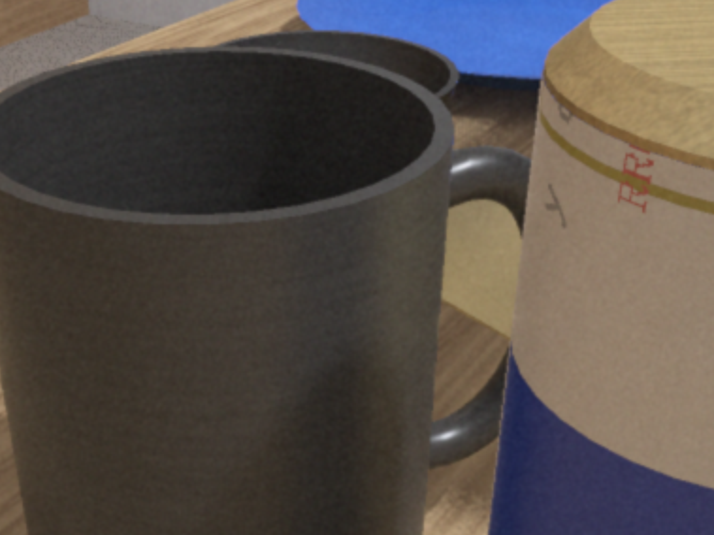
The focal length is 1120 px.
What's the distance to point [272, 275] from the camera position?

Roughly 153mm.

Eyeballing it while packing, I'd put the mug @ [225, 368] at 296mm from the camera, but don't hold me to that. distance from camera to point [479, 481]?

It's 264mm away.

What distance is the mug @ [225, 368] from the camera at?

Estimated at 158mm.

